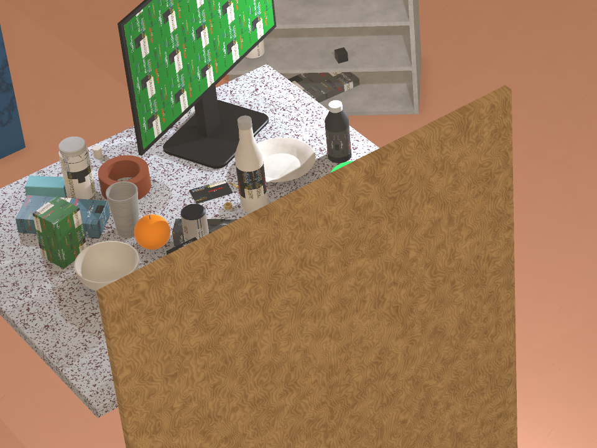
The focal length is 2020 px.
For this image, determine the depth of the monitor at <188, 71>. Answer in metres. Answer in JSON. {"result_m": 4.43}
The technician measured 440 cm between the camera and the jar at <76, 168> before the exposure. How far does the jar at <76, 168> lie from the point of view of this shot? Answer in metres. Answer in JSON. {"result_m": 4.4}
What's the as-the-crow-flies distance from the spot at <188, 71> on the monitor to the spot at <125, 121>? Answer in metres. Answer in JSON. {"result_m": 1.76}
